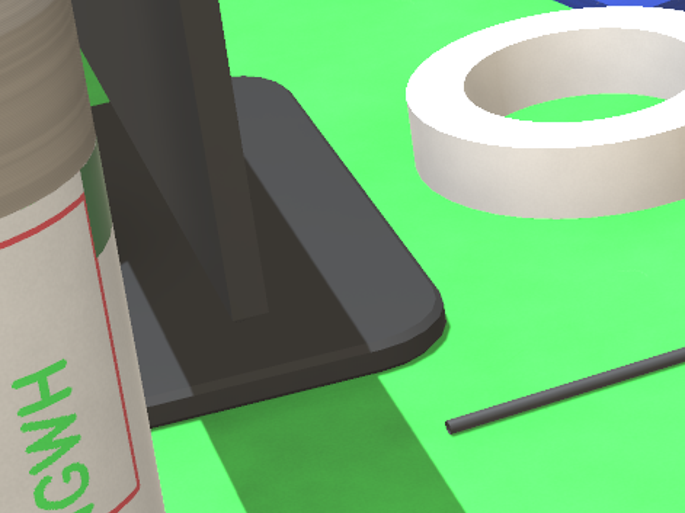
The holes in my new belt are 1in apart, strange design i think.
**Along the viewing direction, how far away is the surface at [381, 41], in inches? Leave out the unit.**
38.7

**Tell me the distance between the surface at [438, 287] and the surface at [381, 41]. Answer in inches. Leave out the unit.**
7.9

